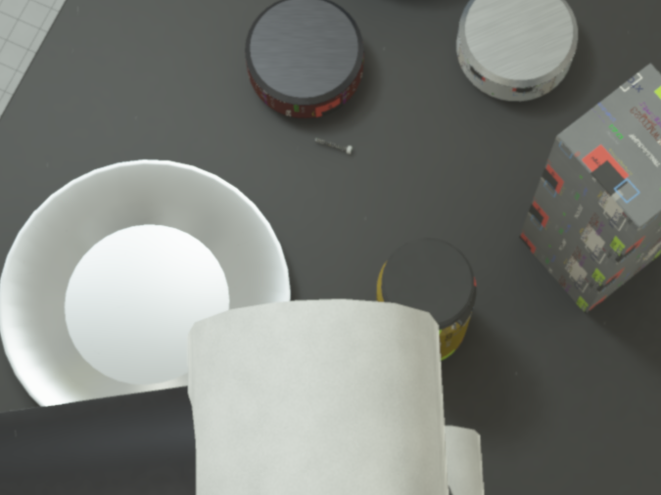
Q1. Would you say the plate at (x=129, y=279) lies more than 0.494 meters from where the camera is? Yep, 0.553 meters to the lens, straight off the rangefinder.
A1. Yes.

